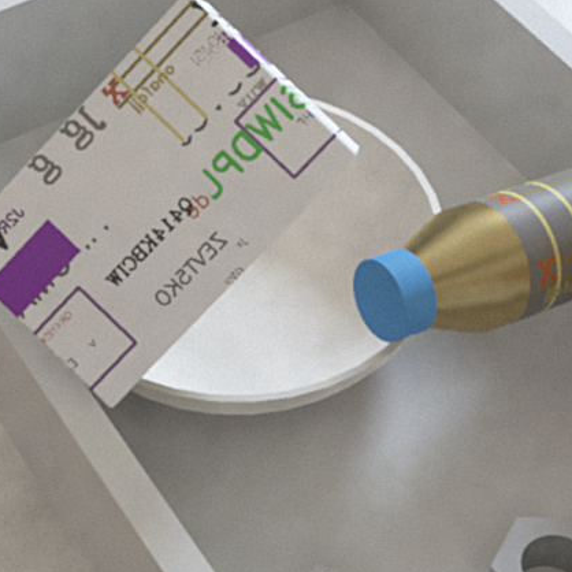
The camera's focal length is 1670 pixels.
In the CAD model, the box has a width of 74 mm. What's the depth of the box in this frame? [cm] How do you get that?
True size: about 7.4 cm (given)
Edges: (69, 120), (235, 278)
Size in the image = sqrt((235 - 69)^2 + (278 - 120)^2) = 229 px
Depth = focal length * true size / size in the image = 1670 * 7.4 / 229 = 54.0 cm
